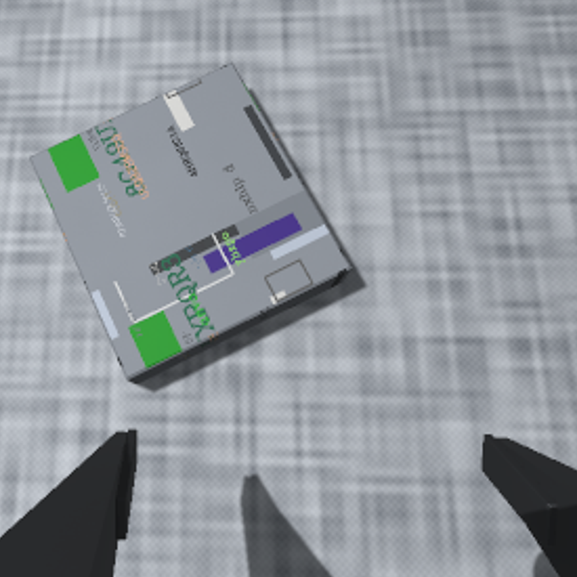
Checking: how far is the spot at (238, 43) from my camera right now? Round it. 10 in.
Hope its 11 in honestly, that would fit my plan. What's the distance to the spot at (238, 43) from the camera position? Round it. 10 in.
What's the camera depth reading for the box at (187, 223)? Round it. 9 in.
